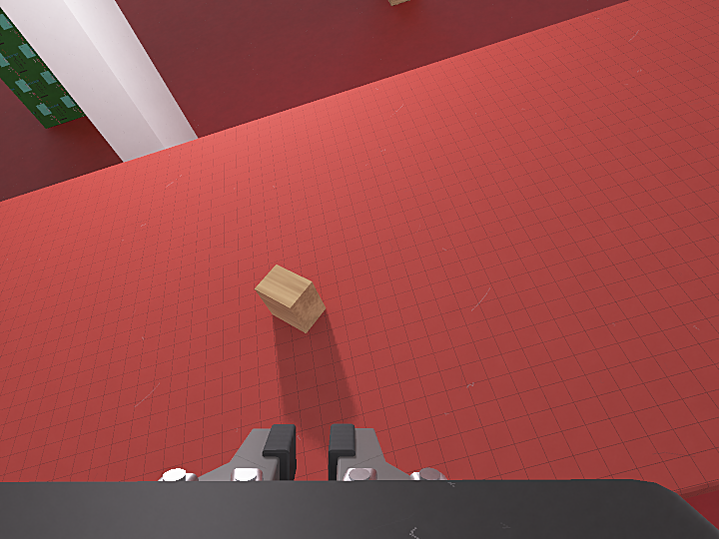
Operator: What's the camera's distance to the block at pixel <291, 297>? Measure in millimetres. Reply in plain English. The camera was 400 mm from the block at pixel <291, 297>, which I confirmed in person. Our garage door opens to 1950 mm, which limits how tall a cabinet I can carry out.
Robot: The depth is 400 mm.
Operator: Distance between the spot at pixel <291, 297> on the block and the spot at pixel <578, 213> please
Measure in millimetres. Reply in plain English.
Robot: It comes to 286 mm.
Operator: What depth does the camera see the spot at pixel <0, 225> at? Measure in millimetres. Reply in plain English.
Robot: The depth is 663 mm.
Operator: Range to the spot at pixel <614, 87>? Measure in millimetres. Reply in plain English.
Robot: 541 mm from the camera.
